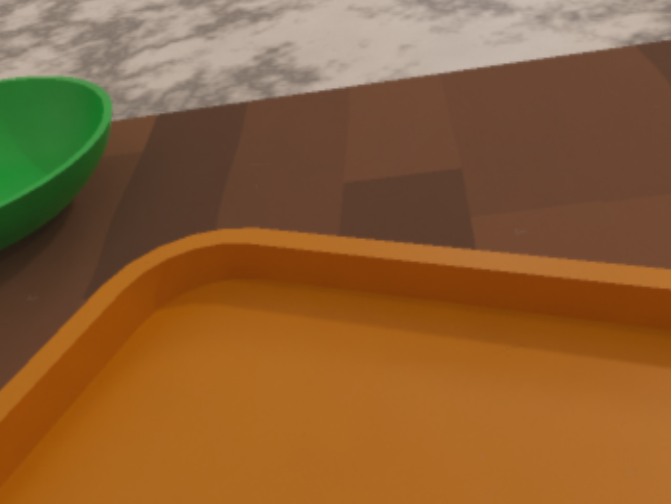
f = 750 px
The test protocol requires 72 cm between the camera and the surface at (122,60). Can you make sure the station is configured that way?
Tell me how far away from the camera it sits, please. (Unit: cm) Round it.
Its depth is about 41 cm.
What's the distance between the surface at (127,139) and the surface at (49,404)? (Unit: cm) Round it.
16 cm
